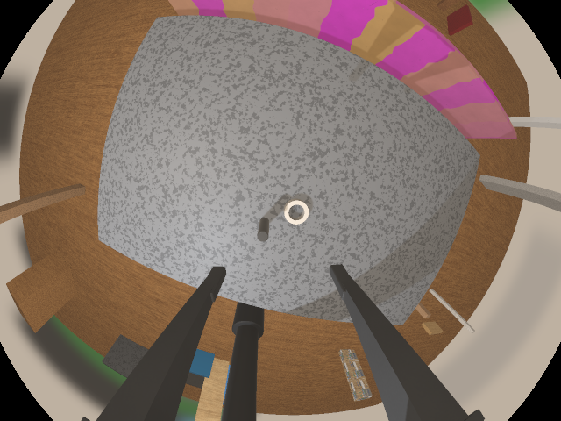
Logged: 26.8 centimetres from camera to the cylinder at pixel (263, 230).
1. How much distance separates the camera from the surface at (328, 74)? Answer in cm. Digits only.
27.1
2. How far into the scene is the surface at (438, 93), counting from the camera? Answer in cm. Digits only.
29.1
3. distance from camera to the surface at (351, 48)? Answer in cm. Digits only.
30.6
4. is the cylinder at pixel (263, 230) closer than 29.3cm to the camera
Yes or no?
Yes.
